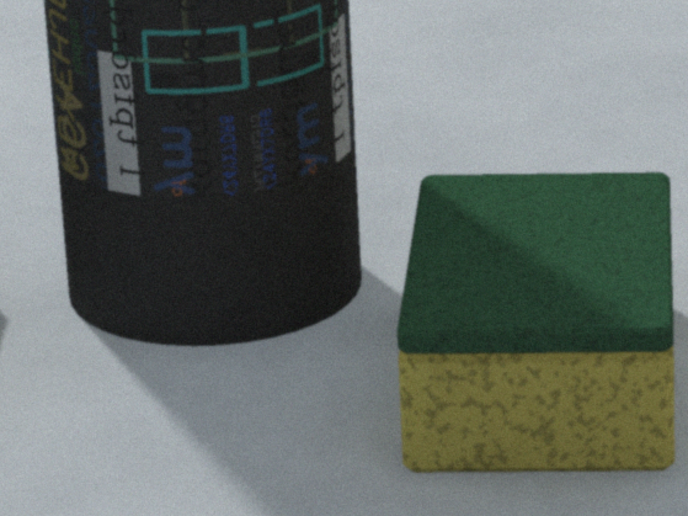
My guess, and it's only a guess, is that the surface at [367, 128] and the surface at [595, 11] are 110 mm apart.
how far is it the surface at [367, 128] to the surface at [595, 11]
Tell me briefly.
The straight-line distance between the surface at [367, 128] and the surface at [595, 11] is 120 mm.
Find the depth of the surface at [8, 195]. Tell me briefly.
Measured from the camera, the surface at [8, 195] is 939 mm away.
